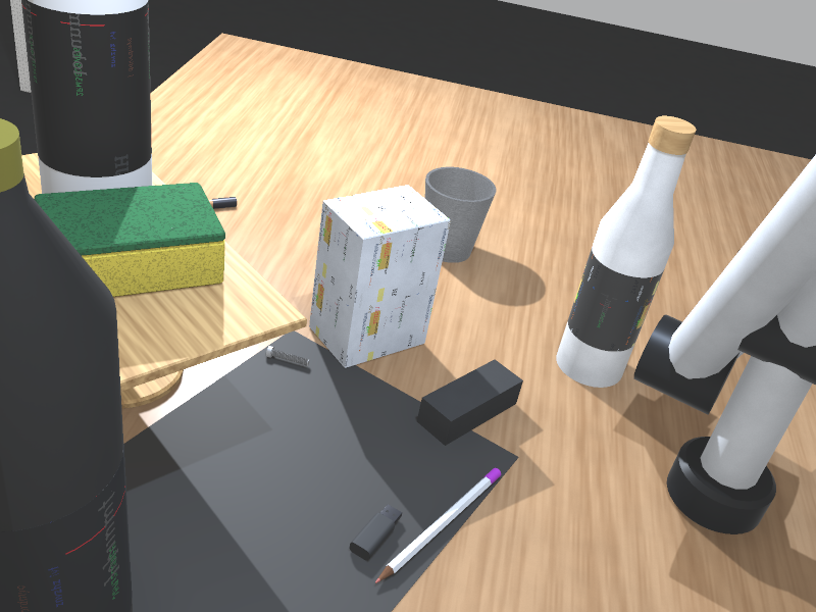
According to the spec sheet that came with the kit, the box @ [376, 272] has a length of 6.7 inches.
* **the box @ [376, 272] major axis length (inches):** 6.7
